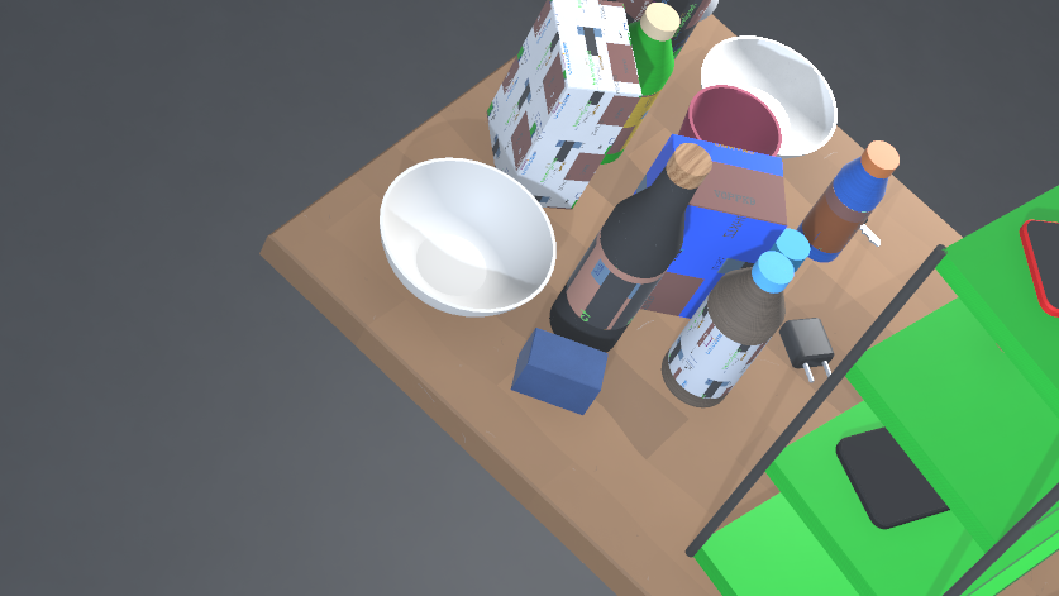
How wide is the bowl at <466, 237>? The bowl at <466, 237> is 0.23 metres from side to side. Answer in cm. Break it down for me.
True size = 23.0 cm (as stated)
Answer: 23.0 cm
